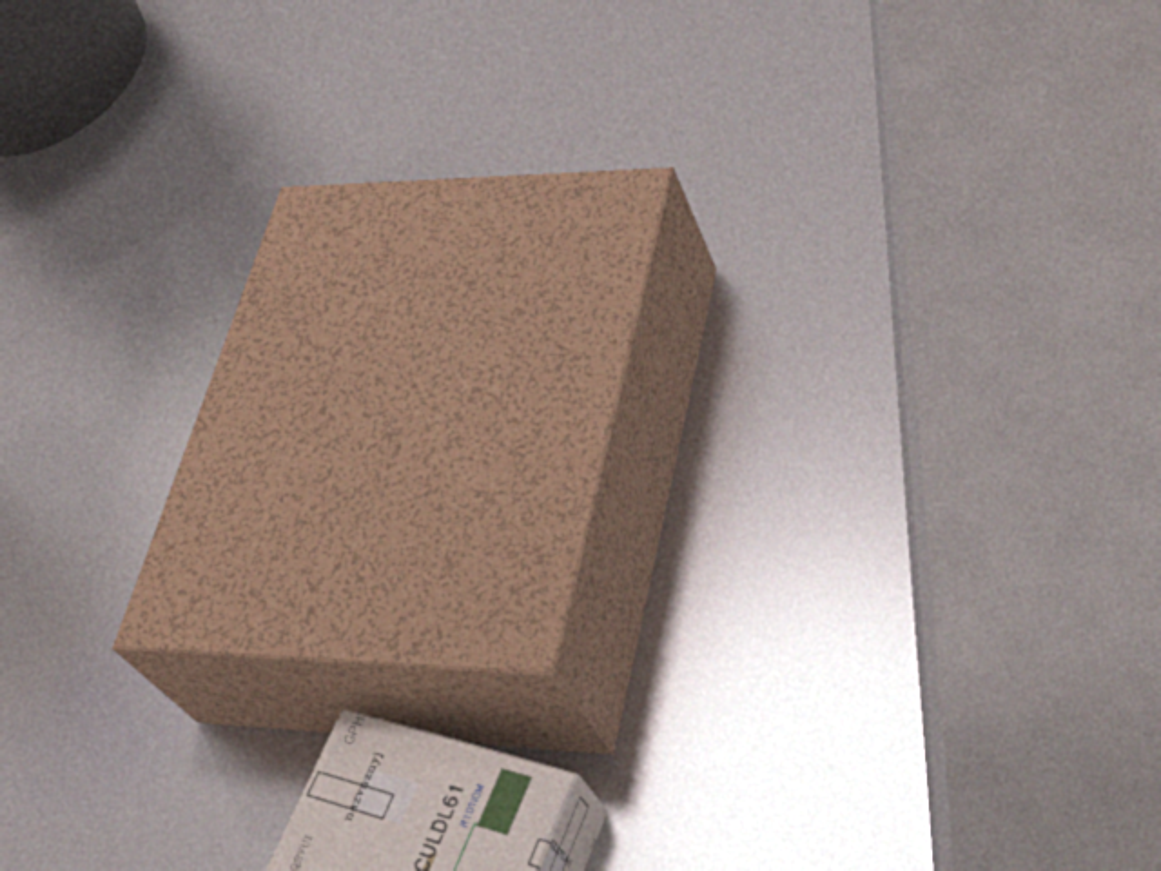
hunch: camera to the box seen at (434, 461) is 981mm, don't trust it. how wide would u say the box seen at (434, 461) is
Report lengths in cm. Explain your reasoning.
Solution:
Depth ~ 56.1 cm
Edges: (205, 395), (668, 494)
Span in pixels = sqrt((668 - 205)**2 + (494 - 395)**2) = 473 px
Focal length ~ 1850 px
Physical span = depth * span in pixels / focal length = 56.1 * 473 / 1850 = 14.3 cm
